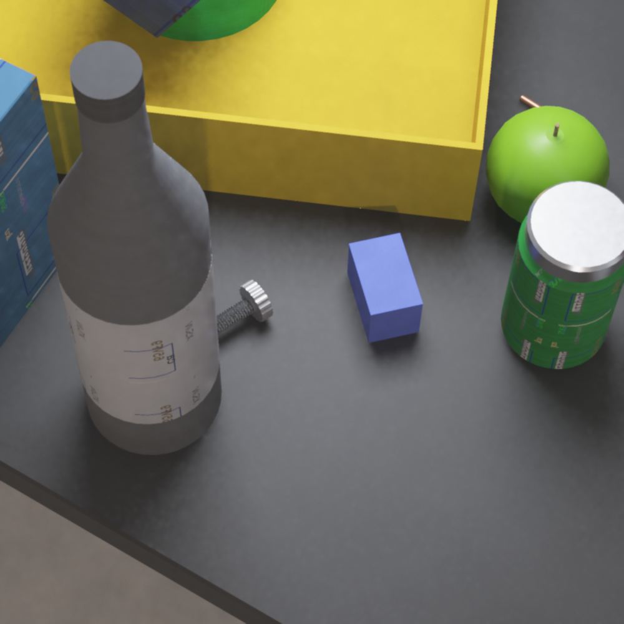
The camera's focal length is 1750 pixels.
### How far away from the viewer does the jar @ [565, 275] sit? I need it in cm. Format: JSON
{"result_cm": 90.4}

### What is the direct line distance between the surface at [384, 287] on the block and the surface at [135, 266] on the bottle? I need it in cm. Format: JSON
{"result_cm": 22.1}

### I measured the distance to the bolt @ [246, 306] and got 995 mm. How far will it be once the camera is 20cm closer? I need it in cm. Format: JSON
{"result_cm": 79.5}

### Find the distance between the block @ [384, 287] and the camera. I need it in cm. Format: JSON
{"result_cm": 98.1}

